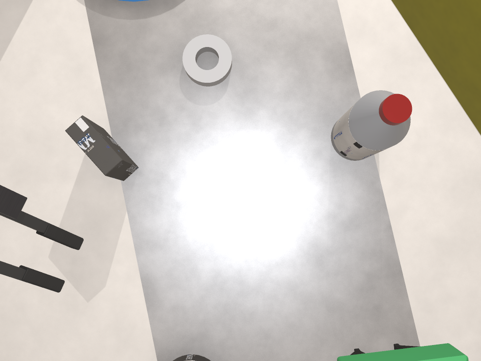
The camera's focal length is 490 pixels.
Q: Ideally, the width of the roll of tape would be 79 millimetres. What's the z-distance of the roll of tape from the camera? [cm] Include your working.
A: True span ≈ 6.6 cm
Edge pixels: (182, 60), (231, 60)
Apparent span = 231 - 182 = 49 px
Distance = focal length · true span / apparent span = 490 · 6.6 / 49 = 66.0 cm
